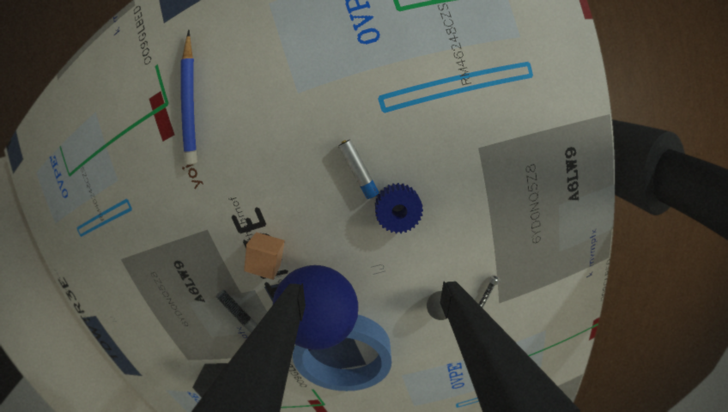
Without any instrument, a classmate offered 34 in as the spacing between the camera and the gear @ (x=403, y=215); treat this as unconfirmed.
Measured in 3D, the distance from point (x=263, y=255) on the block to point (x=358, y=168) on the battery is 3.8 in.
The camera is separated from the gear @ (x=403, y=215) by 8.5 in.
